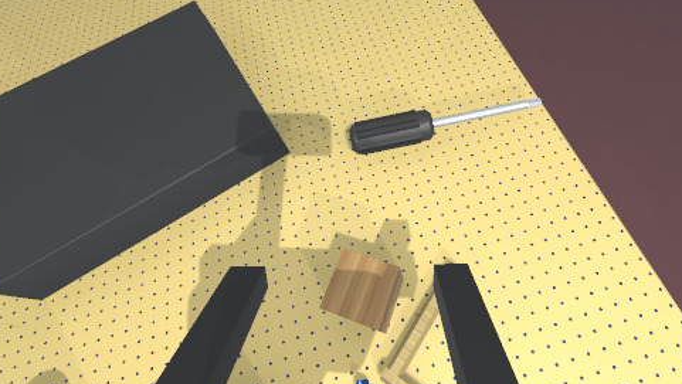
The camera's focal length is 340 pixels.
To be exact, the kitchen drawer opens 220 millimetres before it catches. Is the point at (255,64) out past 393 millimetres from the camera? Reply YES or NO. NO
